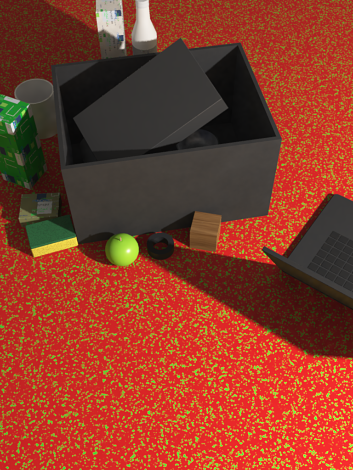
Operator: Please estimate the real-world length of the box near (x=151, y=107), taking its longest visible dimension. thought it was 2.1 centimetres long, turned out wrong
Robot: 25.8 centimetres.
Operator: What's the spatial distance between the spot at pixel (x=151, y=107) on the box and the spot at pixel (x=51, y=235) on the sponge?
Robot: 32.3 centimetres.
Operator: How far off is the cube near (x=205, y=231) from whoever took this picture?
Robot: 114.9 centimetres.
